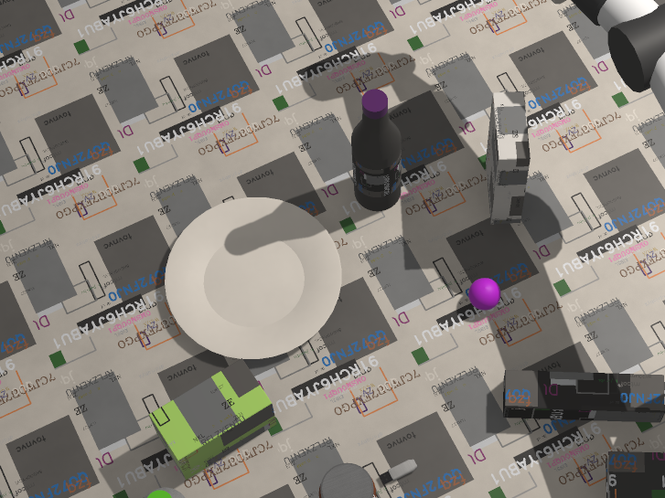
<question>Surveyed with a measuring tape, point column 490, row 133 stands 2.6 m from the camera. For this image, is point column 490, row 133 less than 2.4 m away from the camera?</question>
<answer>no</answer>
